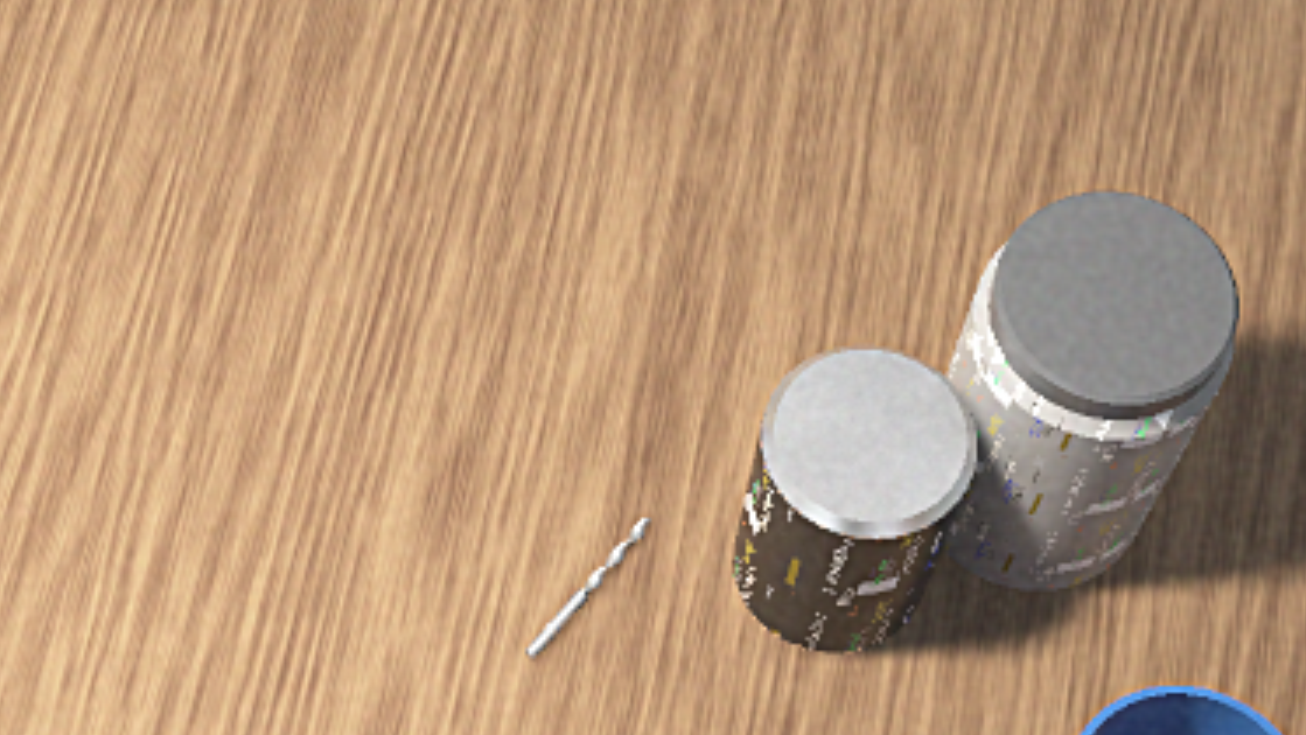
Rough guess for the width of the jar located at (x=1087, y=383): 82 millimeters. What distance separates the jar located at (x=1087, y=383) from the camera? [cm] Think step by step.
Actual span ~ 8.5 cm
Edges: (961, 335), (1186, 447)
Span in pixels = sqrt((1186 - 961)**2 + (447 - 335)**2) = 251 px
Focal length ~ 2580 px
Depth = focal length * actual span / span in pixels = 2580 * 8.5 / 251 = 87.4 cm
